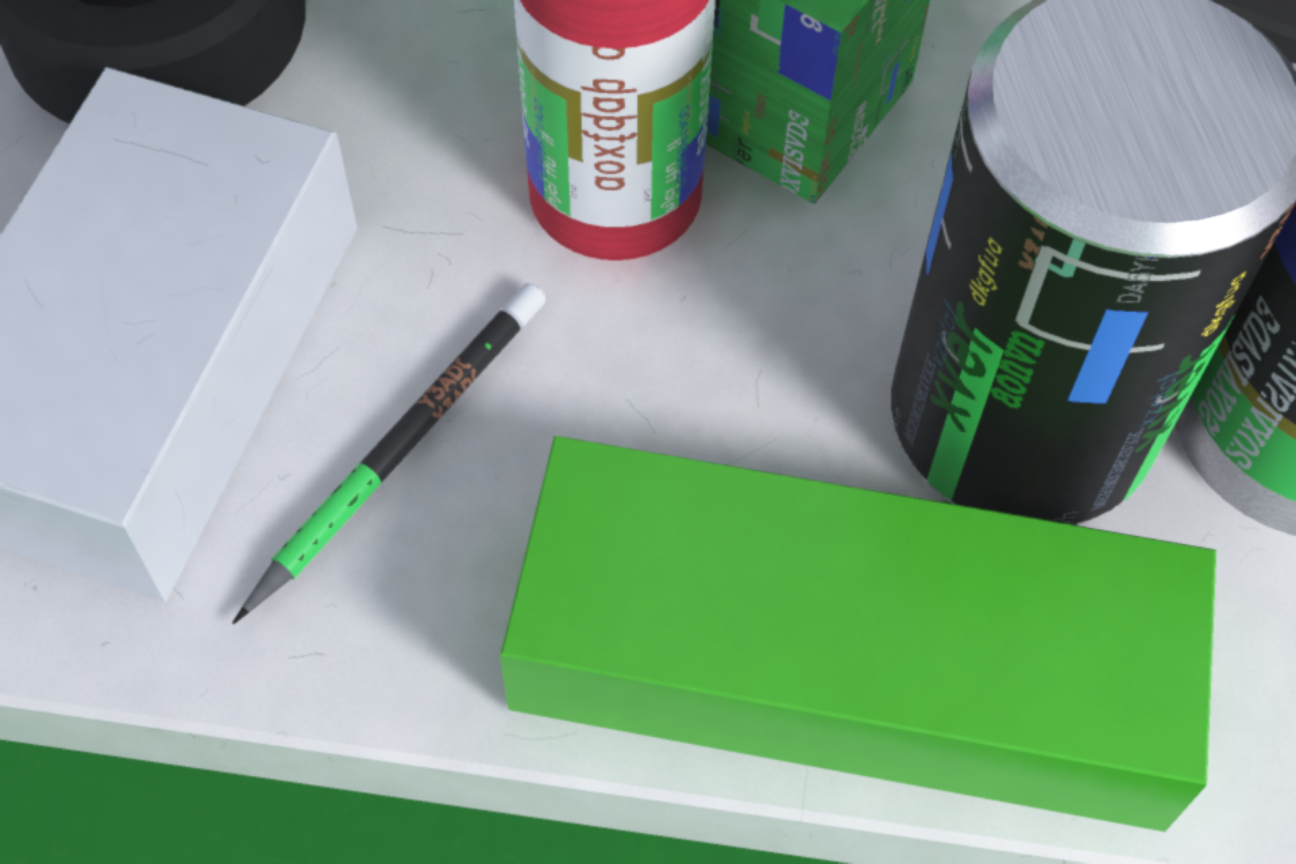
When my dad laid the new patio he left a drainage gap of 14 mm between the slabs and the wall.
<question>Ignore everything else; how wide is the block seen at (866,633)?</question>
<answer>62 mm</answer>
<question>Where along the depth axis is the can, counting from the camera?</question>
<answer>332 mm</answer>
